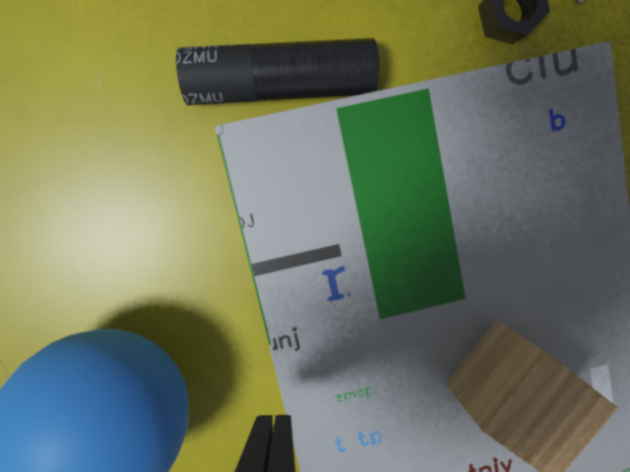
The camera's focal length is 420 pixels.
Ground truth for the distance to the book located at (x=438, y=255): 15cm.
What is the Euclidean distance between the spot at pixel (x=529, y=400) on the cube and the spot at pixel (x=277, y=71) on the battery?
12.9cm
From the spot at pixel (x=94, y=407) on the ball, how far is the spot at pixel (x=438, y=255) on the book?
11.8cm
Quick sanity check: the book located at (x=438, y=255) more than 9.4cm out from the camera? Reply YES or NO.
YES
